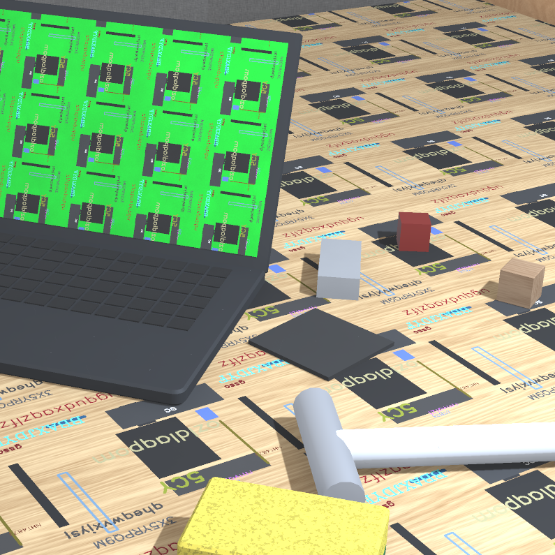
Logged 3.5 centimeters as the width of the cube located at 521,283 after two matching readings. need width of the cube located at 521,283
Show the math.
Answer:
Physical span = 3.5 cm, as given
Answer: 3.5 cm
